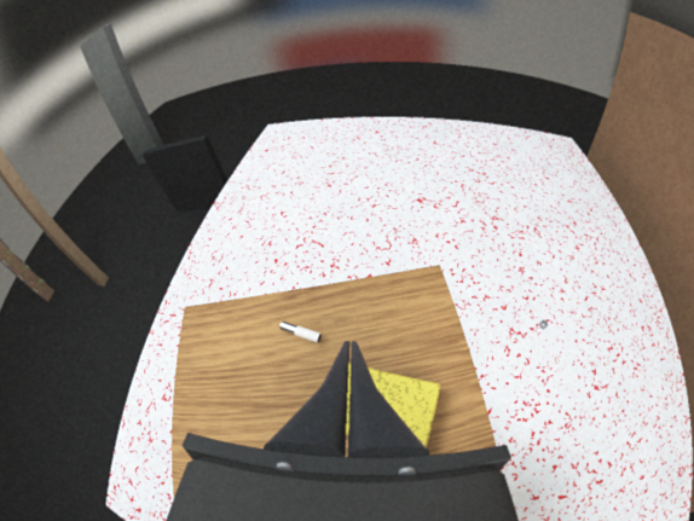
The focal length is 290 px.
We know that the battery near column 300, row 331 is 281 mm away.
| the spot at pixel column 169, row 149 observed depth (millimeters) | 1374 |
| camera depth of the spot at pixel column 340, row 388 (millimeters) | 95 |
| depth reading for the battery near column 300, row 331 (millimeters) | 281 |
